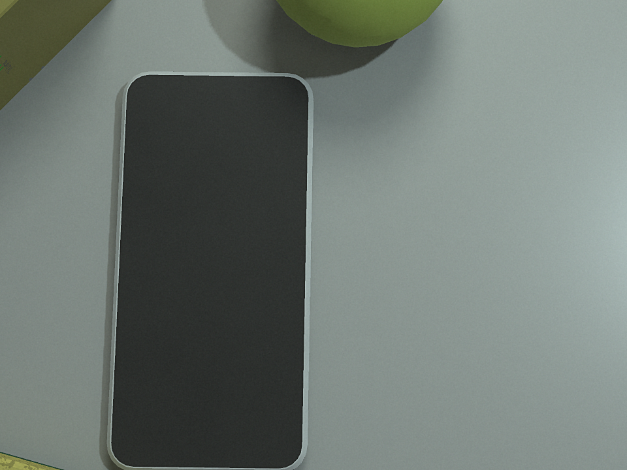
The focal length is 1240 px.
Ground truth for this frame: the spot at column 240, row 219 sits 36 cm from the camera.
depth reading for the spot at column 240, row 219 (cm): 36
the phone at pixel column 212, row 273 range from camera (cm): 35.7
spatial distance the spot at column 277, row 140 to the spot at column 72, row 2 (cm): 7.1
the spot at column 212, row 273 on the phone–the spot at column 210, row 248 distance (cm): 0.7
